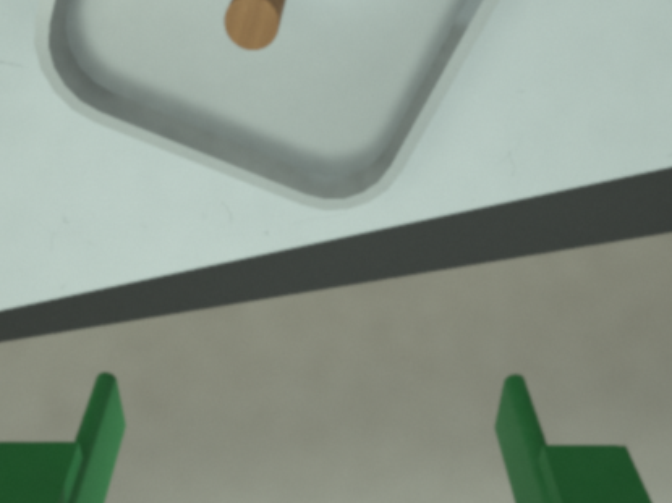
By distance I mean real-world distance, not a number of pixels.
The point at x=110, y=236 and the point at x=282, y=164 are 113mm apart.
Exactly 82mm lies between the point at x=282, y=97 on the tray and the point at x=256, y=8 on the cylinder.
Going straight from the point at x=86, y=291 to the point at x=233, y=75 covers 172mm.
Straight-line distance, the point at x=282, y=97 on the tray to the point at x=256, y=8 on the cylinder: 82mm.
